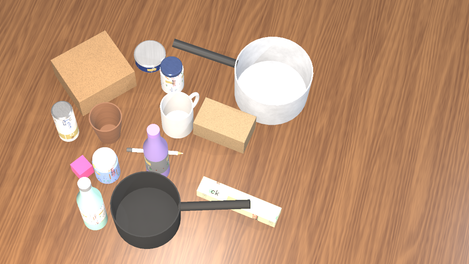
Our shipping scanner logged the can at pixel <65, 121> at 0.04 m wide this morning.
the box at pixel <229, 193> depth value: 1.69 m
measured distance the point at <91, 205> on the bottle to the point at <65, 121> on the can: 0.19 m
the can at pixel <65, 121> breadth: 0.04 m
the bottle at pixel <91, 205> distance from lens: 1.58 m
